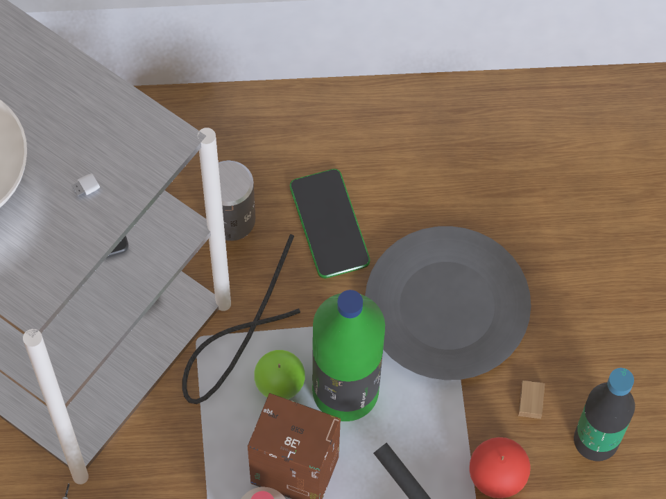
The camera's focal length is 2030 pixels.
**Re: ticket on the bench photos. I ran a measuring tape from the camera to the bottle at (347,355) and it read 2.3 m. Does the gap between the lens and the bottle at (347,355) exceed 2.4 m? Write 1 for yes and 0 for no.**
0

